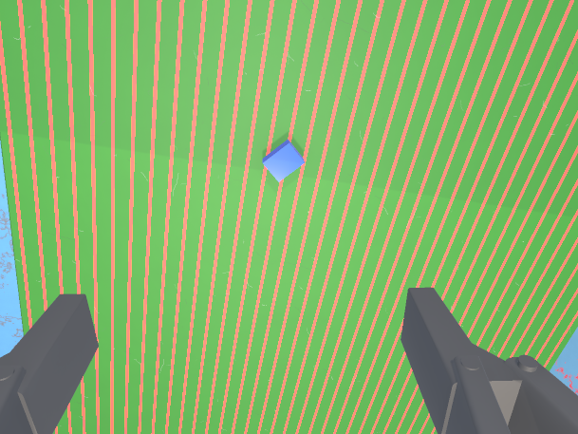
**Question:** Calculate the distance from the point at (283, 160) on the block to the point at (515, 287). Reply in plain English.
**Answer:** approx 33.9cm

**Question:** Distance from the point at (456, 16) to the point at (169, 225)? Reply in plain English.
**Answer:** It comes to 34.5cm.

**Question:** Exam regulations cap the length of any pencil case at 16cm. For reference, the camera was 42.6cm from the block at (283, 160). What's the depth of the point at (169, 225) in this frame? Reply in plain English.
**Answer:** It's 46.5cm away.

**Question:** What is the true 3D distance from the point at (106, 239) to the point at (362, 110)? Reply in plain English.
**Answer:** Straight line: 30.2cm.

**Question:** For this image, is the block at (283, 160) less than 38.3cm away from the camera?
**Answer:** No

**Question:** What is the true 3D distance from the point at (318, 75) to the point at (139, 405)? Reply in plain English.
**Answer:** I get 48.9cm.

